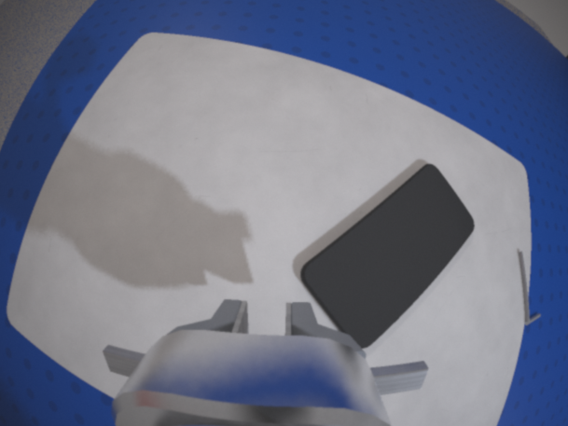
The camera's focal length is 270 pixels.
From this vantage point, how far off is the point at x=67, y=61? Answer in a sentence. Along the camera's viewing axis, the point at x=67, y=61 is 21 cm out.
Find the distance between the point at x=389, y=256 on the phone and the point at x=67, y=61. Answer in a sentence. The distance from the point at x=389, y=256 on the phone to the point at x=67, y=61 is 40 cm.
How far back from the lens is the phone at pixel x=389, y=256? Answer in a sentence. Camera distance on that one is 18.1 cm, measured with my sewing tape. The z-distance from the camera to the phone at pixel x=389, y=256 is 18.1 cm.
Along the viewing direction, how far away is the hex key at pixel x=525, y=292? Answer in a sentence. The distance from the camera to the hex key at pixel x=525, y=292 is 19 cm.
